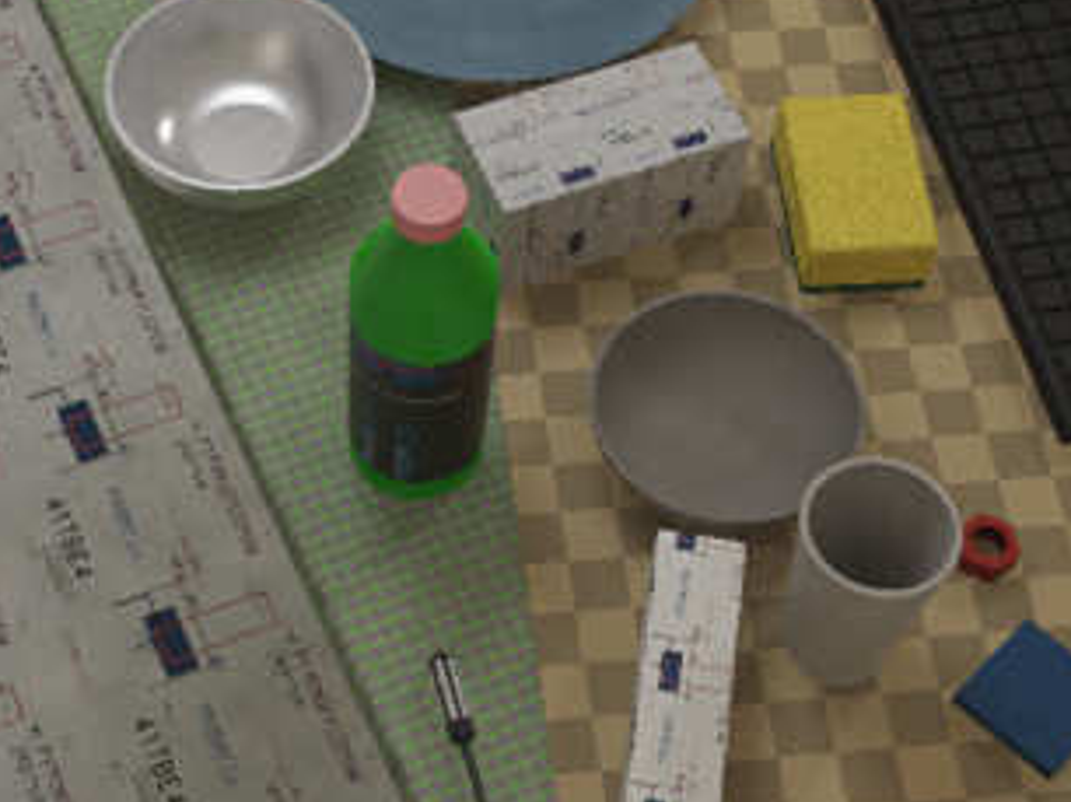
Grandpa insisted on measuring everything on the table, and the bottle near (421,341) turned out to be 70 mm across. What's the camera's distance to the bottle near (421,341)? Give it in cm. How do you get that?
Actual size = 7.0 cm (from the question)
Edges: (352, 329), (495, 335)
Apparent size = sqrt((495 - 352)^2 + (335 - 329)^2) = 143 px
Focal length ≈ 2270 px
Depth = focal length * actual size / apparent size = 2270 * 7.0 / 143 = 111.1 cm
